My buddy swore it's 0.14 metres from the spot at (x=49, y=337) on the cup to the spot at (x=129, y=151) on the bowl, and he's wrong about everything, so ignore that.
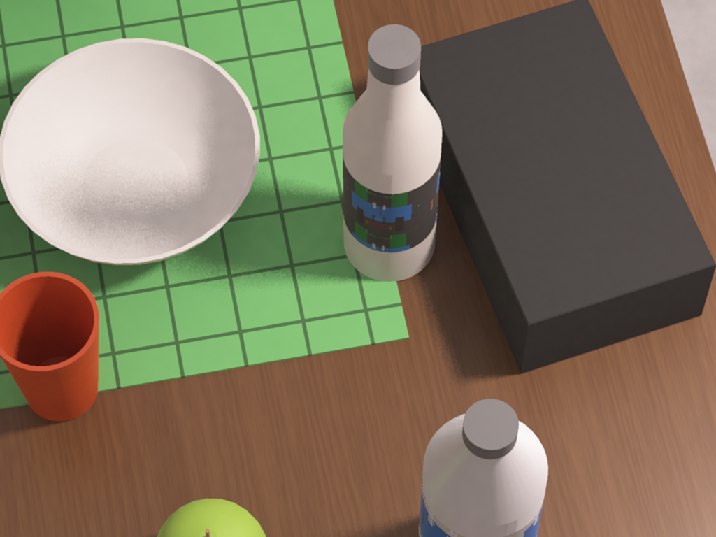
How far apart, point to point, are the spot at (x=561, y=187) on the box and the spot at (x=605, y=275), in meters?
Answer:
0.07 metres
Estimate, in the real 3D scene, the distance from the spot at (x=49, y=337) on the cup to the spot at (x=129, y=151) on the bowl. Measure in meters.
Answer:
0.16 metres
